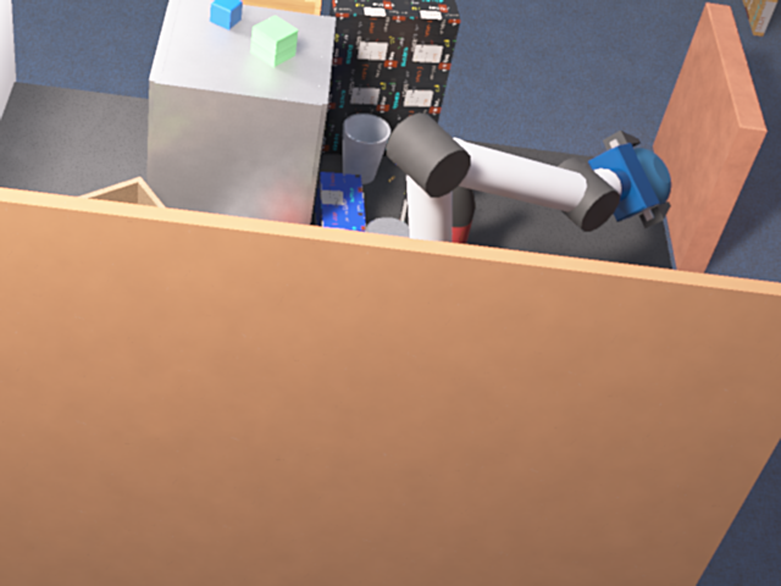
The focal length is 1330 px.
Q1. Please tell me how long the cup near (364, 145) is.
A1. Approximately 10 cm.

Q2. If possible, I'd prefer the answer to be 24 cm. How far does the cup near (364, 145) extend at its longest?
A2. Approximately 10 cm.

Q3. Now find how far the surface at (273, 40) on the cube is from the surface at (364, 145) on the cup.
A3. Approximately 34 cm.

